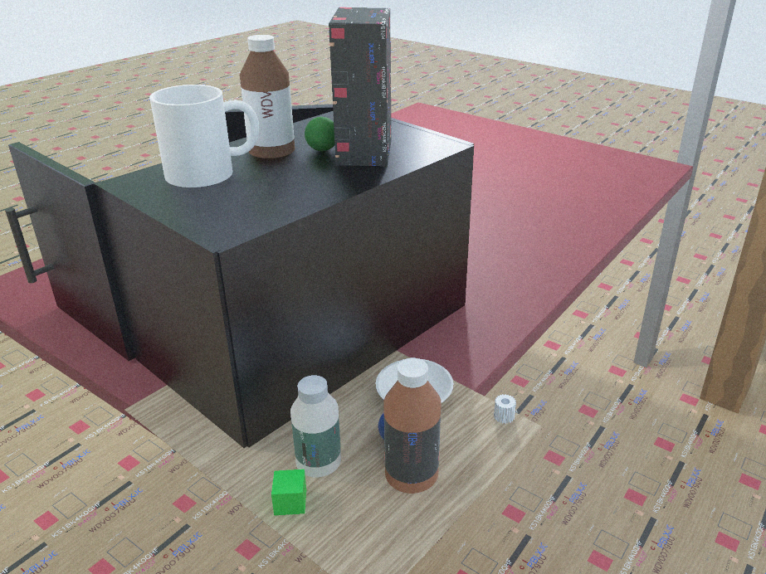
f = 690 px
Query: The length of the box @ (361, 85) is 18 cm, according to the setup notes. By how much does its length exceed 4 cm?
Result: 14 cm.
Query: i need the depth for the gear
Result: About 80 cm.
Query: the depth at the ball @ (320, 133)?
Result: About 84 cm.
